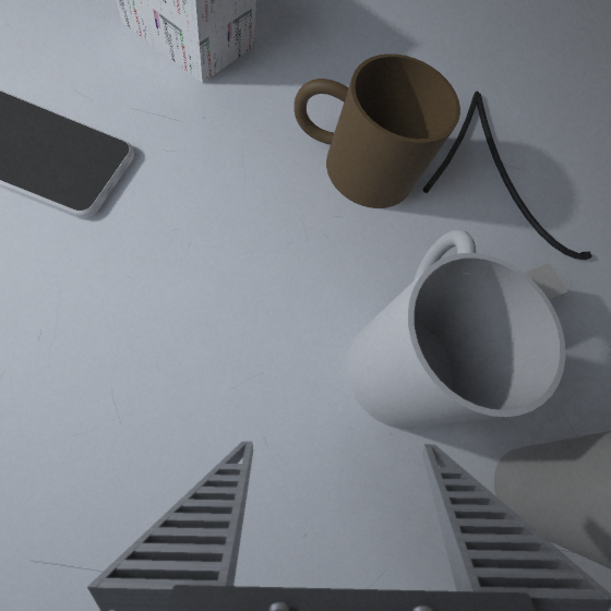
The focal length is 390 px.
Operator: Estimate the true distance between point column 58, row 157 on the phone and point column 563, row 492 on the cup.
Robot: Roughly 0.388 meters.
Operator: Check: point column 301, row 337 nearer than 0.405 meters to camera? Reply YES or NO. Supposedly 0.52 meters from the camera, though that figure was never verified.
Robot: YES.
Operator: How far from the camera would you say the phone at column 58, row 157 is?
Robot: Roughly 0.291 meters.
